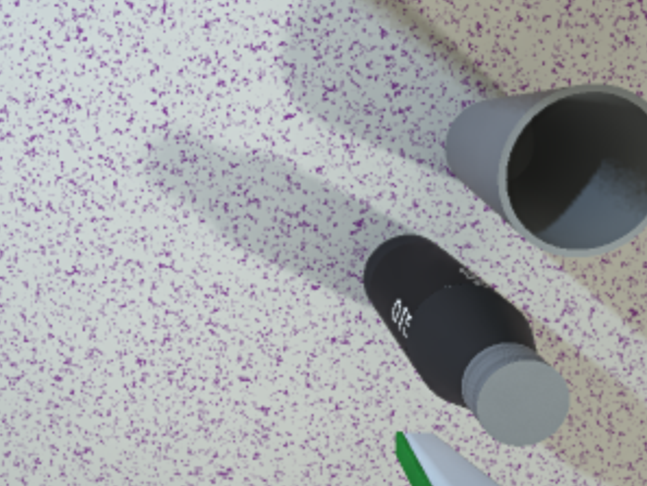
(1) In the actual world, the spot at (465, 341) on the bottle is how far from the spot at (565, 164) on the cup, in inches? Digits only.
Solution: 4.6
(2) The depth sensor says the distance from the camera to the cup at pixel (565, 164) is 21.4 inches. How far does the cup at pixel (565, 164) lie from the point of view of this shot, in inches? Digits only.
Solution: 21.4
